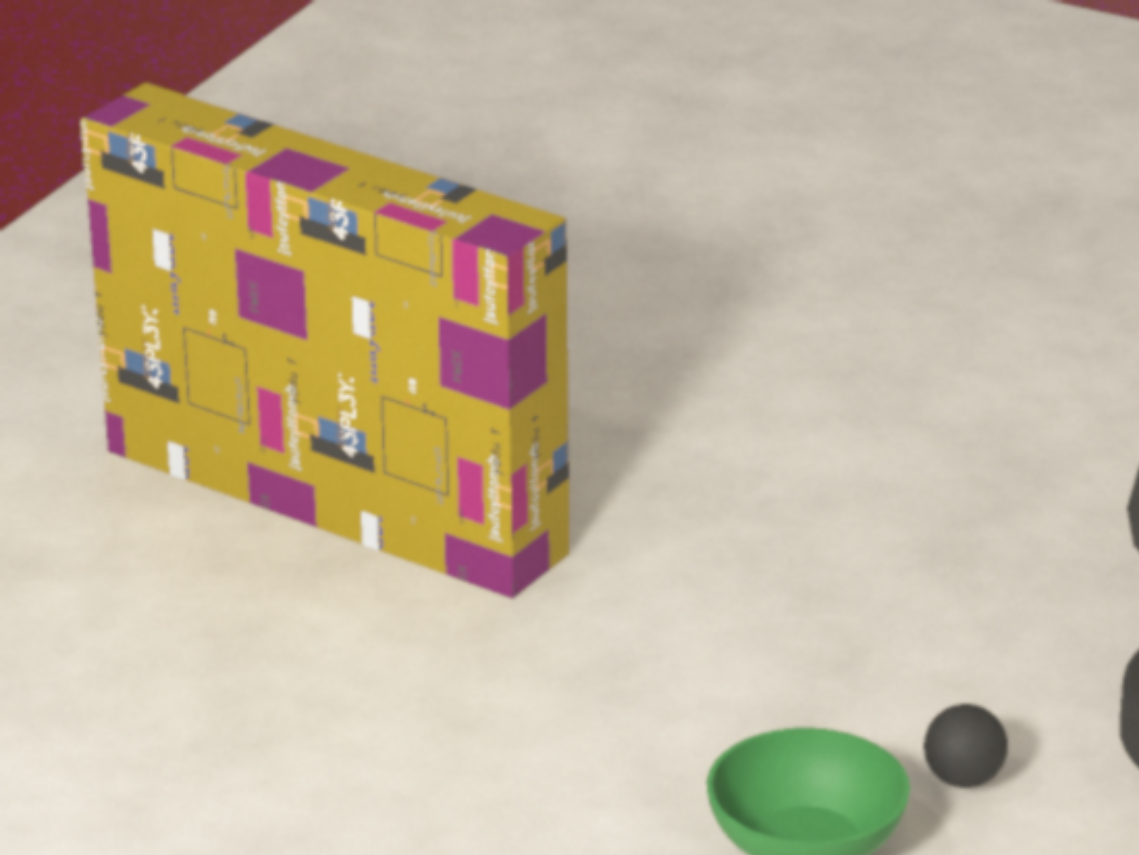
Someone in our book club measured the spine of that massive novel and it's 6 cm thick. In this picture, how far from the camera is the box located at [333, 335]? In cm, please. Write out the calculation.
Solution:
Real size: about 28.2 cm
Opposite edges: (94, 265), (569, 417)
Size in pixels = sqrt((569 - 94)^2 + (417 - 265)^2) = 499 px
Focal length: about 4190 px
Distance = focal length * real size / size in pixels = 4190 * 28.2 / 499 = 236.8 cm
